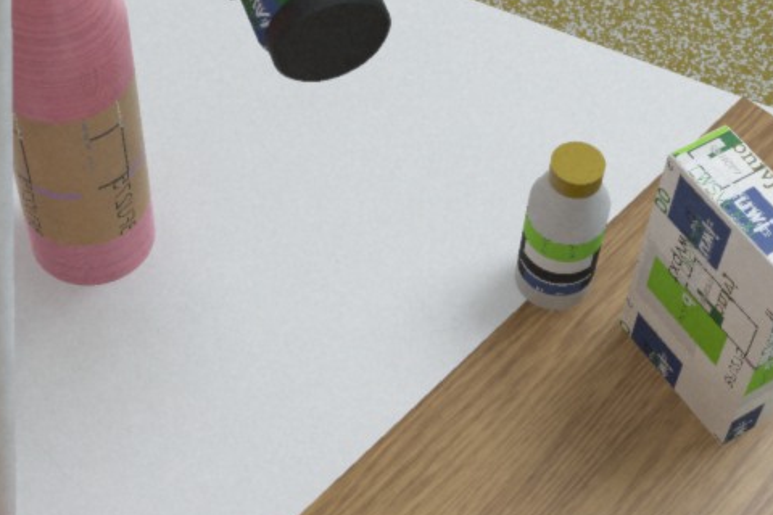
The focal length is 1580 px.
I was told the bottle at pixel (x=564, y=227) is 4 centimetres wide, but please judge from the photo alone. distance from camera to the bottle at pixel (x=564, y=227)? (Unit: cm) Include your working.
True size: about 4.3 cm
Edge pixels: (526, 217), (603, 233)
Size in the image = sqrt((603 - 526)^2 + (233 - 217)^2) = 79 px
Depth = focal length * true size / size in the image = 1580 * 4.3 / 79 = 86.0 cm
